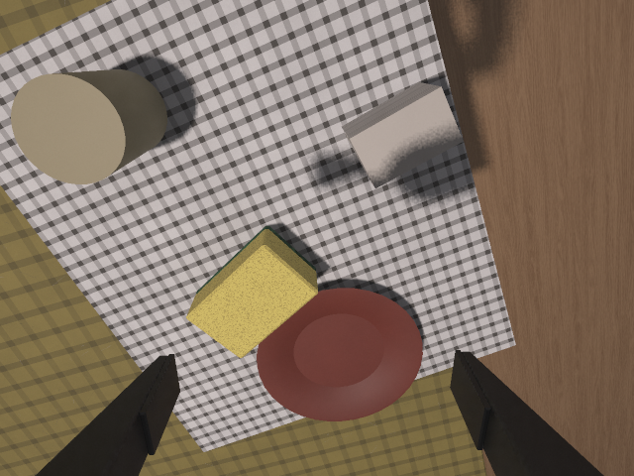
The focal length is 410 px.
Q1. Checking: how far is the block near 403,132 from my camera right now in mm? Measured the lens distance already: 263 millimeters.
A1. 263

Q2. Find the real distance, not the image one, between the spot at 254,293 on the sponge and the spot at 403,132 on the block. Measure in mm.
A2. 160

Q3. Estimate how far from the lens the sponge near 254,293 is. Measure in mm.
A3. 316

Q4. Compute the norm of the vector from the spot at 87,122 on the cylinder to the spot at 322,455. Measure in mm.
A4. 401

